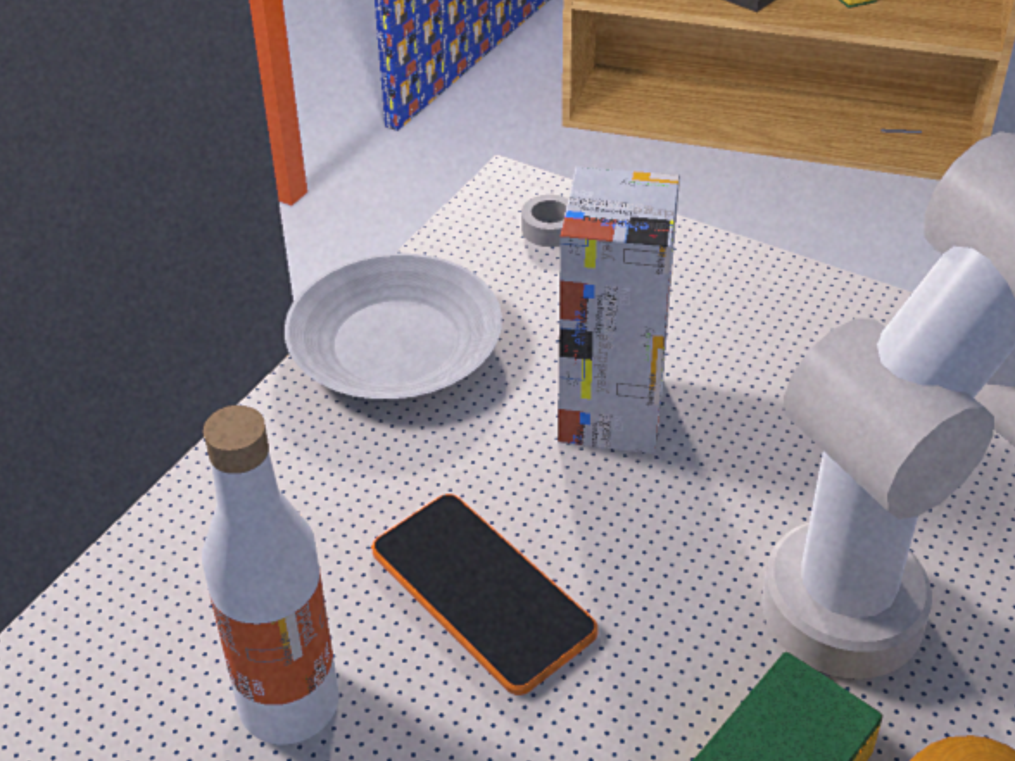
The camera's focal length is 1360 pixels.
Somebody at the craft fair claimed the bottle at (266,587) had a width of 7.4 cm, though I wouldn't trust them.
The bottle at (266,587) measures 5.7 cm across.
